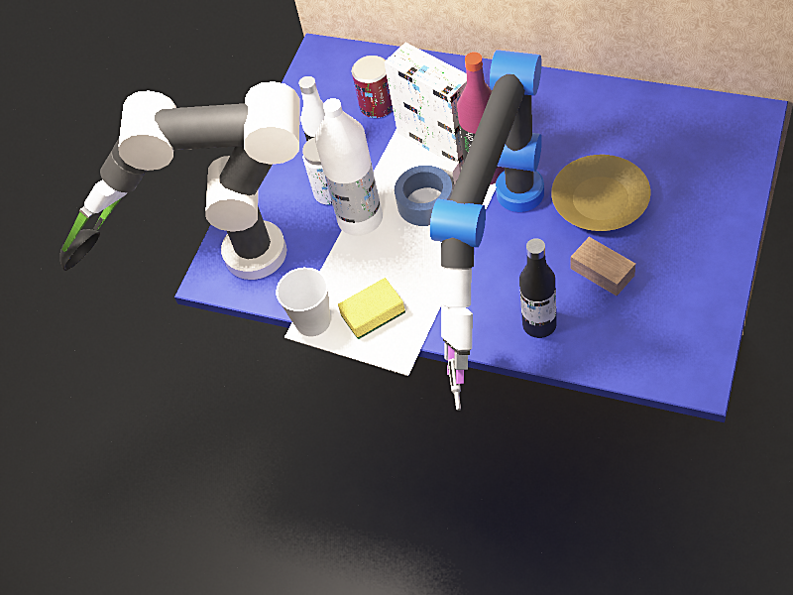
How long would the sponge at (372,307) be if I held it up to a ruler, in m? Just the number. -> 0.1
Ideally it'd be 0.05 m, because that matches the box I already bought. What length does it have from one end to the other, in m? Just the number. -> 0.1
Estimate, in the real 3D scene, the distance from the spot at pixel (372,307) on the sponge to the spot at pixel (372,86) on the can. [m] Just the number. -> 0.49
